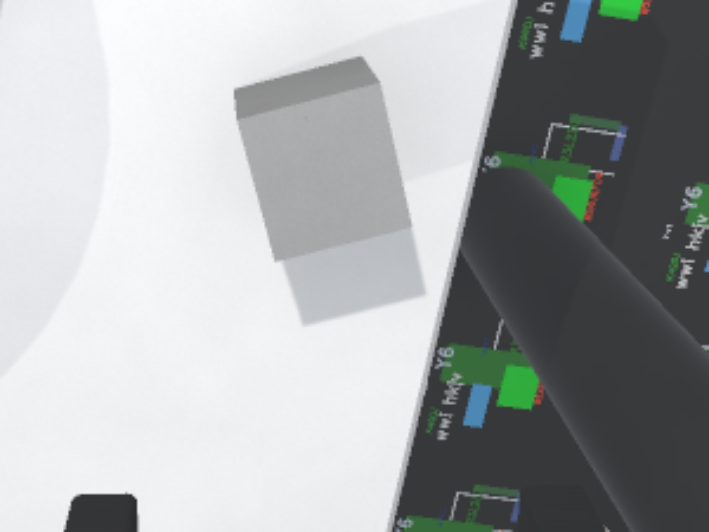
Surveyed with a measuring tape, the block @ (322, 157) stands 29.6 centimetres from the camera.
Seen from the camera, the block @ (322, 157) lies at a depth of 29.6 centimetres.
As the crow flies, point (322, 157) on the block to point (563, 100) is 94.9 centimetres.
